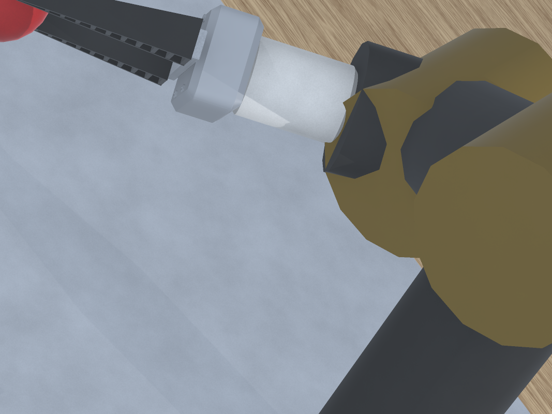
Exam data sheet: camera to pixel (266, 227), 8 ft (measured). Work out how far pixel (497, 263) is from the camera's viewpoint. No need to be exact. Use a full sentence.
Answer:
The z-distance from the camera to pixel (497, 263) is 5 ft.
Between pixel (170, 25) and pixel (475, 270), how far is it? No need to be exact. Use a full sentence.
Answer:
In the real scene, pixel (475, 270) and pixel (170, 25) are separated by 1 ft, point to point.
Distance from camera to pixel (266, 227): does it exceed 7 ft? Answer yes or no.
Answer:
yes
